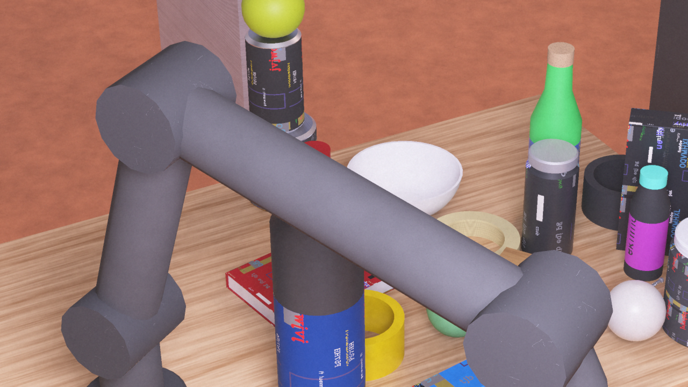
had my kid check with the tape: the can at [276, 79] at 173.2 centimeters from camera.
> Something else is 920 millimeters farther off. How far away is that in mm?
It works out to 2652 millimeters.
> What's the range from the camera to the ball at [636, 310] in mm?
1561 millimeters.
